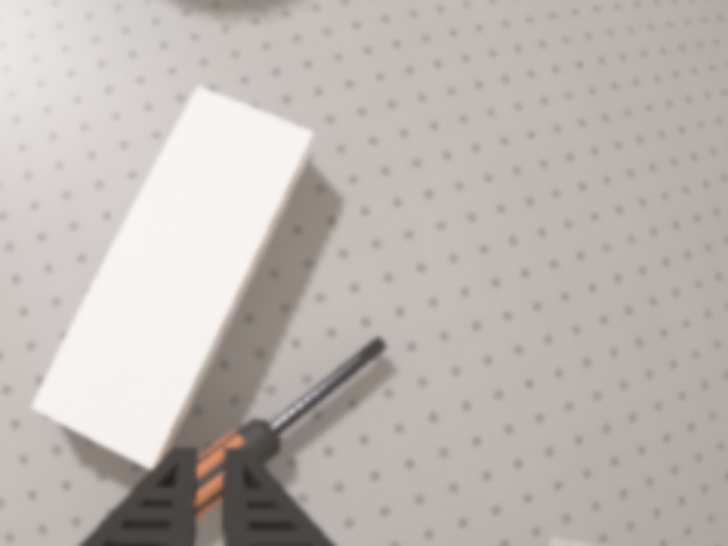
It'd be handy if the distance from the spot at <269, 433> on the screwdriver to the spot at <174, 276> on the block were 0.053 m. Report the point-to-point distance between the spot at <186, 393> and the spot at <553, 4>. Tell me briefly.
About 0.226 m, straight-line.
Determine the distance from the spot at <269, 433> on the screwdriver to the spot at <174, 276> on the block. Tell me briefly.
roughly 0.058 m
